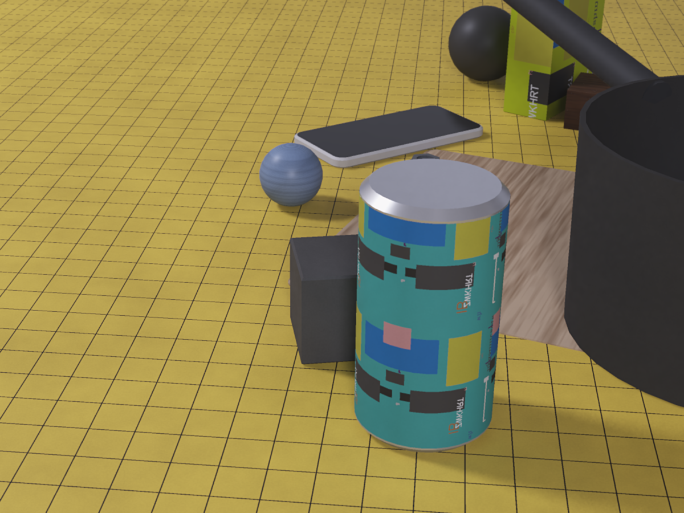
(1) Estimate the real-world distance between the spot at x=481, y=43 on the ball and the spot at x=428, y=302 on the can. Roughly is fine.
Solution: 22 inches
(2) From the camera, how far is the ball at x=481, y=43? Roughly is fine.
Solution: 40 inches
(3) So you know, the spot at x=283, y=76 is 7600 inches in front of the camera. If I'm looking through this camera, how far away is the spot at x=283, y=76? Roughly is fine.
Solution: That 7600 inches doesn't fit this picture. I'd estimate 42 inches.
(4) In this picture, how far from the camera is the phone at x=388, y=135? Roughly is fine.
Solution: 35 inches
